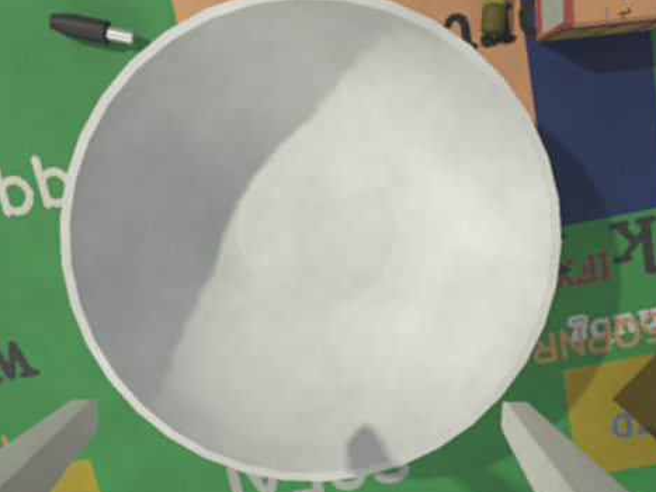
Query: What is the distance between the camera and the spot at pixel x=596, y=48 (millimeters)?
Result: ~225 mm
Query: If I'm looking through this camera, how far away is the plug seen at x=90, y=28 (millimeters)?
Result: ~217 mm
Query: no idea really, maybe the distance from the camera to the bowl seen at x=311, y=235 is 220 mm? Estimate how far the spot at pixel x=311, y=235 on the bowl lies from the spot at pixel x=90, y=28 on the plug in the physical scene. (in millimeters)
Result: ~115 mm
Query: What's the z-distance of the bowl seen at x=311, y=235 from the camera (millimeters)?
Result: ~235 mm
